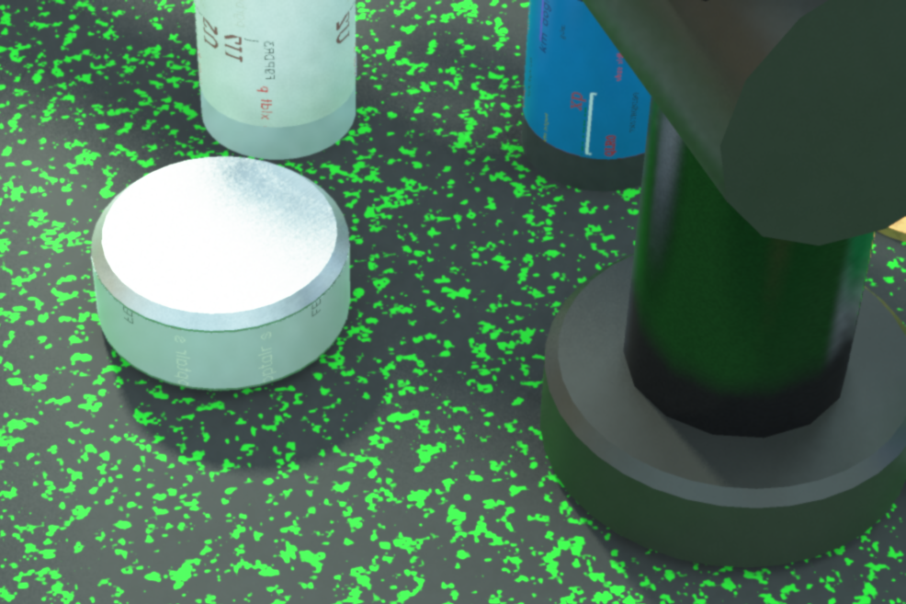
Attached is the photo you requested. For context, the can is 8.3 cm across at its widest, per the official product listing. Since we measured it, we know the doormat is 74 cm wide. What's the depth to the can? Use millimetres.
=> 768 mm
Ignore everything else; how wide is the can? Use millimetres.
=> 83 mm
